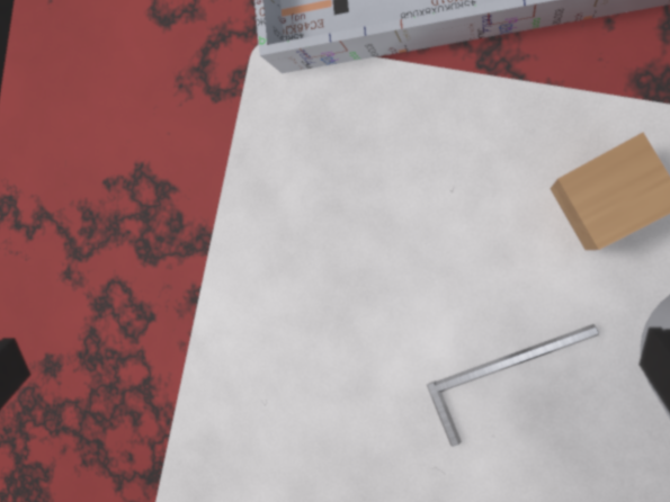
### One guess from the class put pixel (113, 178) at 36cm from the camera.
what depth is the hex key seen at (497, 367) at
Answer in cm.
21

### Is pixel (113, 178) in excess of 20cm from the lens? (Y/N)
Y.

